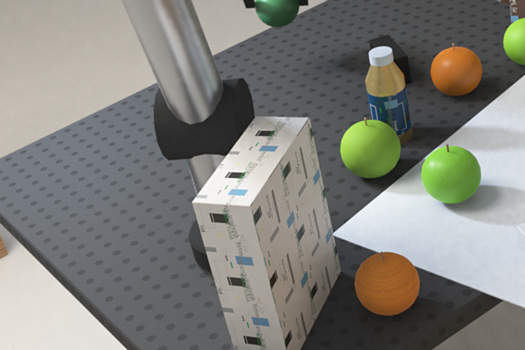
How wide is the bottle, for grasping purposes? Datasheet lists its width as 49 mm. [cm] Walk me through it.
Physical span = 4.9 cm (your figure)
There's nothing to calculate: the width is 4.9 cm.
